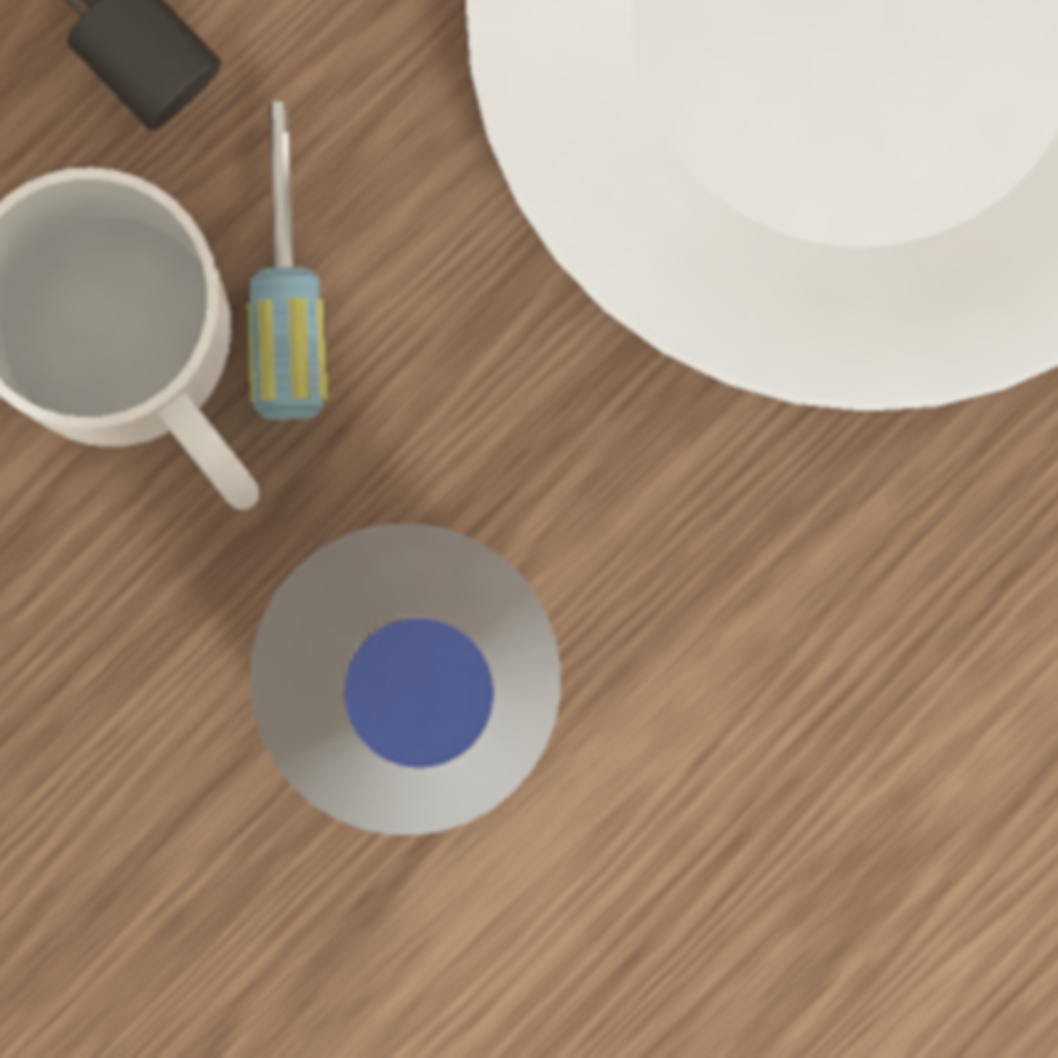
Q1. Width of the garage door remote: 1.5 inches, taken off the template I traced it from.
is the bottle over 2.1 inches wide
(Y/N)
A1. Y

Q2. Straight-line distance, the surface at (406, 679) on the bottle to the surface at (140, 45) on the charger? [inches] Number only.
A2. 13.4

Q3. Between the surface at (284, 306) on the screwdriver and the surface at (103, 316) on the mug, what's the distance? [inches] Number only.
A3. 2.4

